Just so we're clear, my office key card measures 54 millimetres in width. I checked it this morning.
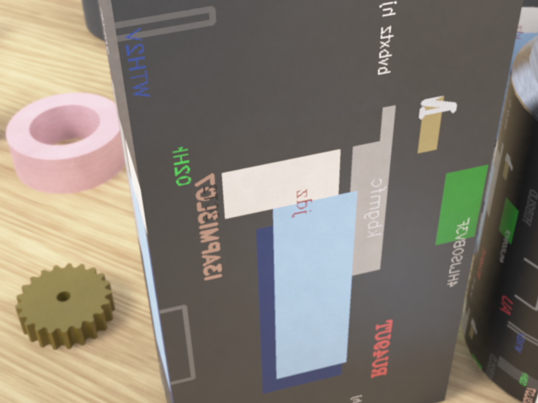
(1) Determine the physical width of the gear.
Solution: 35 millimetres
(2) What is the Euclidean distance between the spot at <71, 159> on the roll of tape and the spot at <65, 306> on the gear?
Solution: 79 millimetres
